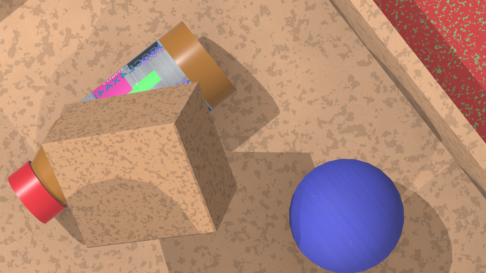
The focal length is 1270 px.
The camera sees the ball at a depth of 59.9 cm.
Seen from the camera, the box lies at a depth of 56 cm.
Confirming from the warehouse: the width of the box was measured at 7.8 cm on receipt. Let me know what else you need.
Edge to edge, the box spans 7.8 cm.
